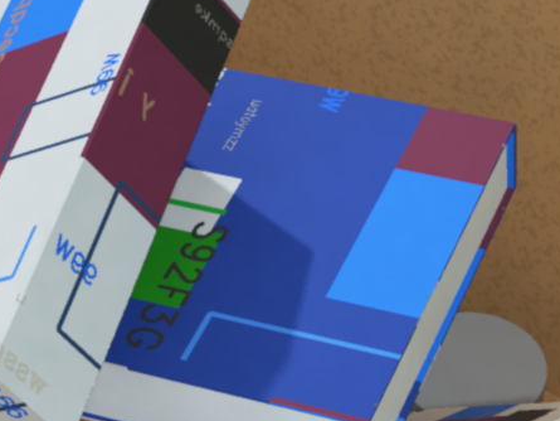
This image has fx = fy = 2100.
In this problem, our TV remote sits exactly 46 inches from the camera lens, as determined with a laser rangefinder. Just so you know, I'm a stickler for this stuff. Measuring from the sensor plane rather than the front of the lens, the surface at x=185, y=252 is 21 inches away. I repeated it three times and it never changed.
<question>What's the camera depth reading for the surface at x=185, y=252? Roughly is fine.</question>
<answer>21 inches</answer>
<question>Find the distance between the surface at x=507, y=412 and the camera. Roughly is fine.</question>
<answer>around 23 inches</answer>
